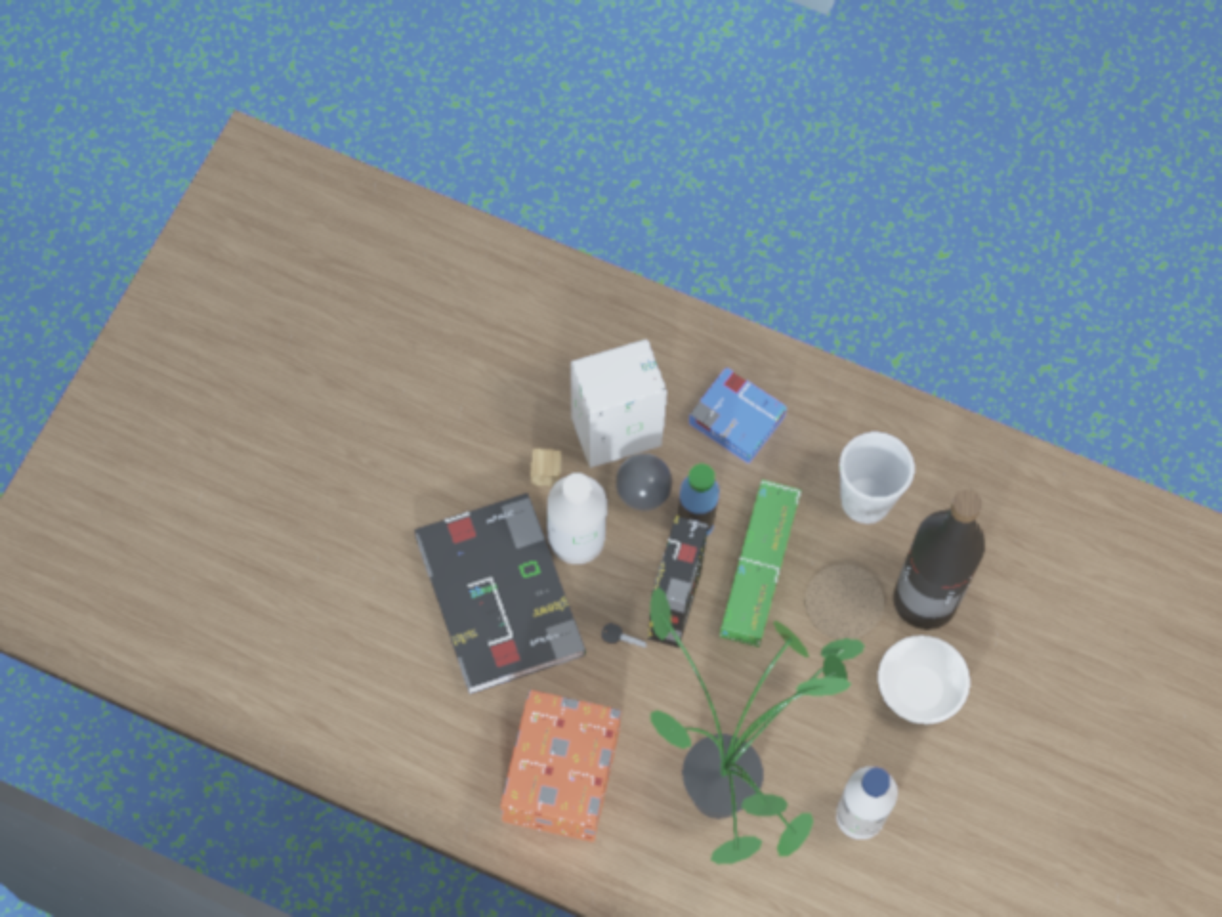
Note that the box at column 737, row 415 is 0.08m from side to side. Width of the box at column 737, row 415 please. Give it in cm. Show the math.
Real span = 8.0 cm, as given
So the width is 8.0 cm.
